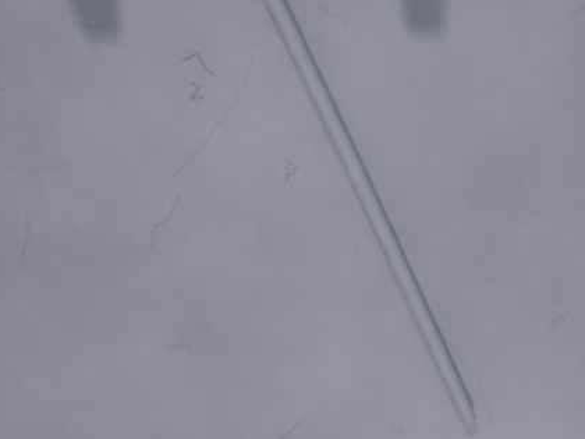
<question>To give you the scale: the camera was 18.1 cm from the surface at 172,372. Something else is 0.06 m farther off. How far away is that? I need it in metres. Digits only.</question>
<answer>0.241</answer>
